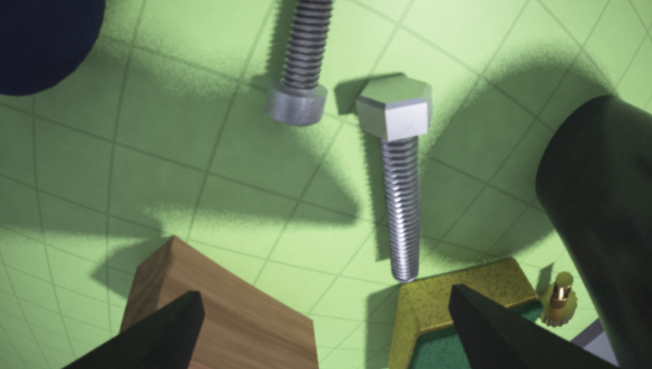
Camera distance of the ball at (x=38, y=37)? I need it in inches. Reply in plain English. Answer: 1.7 inches, roughly.
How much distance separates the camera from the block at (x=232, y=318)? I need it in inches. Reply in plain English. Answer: The camera is 4.7 inches from the block at (x=232, y=318).
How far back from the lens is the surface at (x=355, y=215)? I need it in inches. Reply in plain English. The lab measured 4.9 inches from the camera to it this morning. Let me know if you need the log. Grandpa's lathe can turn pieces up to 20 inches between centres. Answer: The answer is 4.9 inches.
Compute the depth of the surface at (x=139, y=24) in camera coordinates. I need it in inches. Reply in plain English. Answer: 2.9 inches.
